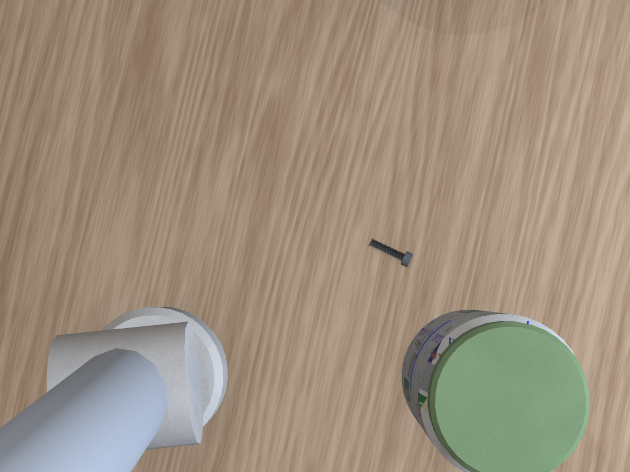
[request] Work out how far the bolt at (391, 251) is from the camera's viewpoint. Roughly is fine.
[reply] 61 centimetres
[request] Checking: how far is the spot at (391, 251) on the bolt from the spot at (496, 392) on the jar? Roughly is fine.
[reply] 16 centimetres
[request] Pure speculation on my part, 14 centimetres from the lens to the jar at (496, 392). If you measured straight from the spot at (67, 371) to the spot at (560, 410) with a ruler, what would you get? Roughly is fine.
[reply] 20 centimetres
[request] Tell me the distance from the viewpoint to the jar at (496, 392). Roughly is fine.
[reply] 47 centimetres
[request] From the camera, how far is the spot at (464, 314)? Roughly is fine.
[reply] 54 centimetres
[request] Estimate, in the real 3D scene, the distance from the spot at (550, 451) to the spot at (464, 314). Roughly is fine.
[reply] 9 centimetres
